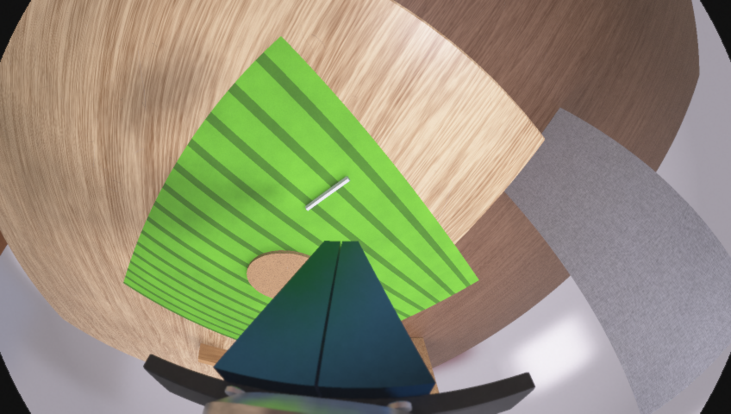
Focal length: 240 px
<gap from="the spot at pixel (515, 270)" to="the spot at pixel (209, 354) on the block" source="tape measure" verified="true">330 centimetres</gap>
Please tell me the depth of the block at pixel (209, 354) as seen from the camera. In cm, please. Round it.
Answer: 45 centimetres
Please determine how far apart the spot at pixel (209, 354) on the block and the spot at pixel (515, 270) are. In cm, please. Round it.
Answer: 330 centimetres
